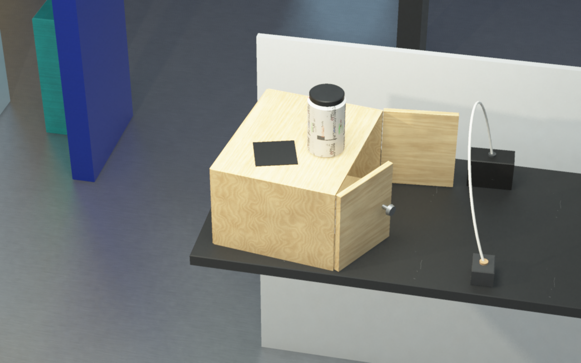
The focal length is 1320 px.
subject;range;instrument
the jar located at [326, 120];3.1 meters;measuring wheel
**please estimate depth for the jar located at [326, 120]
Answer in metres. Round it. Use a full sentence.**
The range from the camera to the jar located at [326, 120] is 3.1 meters.

